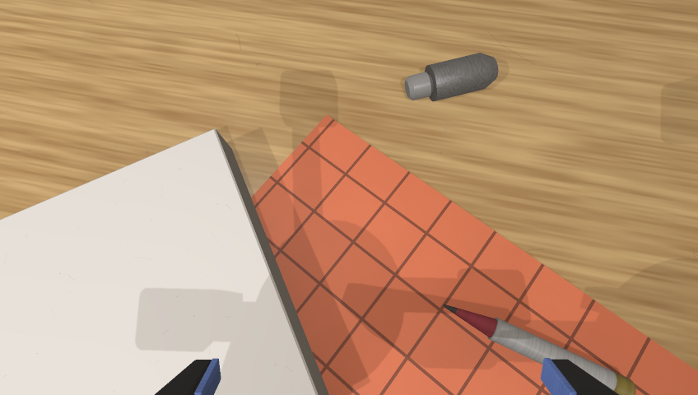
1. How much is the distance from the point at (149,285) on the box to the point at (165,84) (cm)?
Around 13.4 cm
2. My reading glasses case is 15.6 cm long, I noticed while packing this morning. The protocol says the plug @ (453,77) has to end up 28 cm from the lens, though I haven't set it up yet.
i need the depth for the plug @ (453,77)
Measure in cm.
Around 19.9 cm
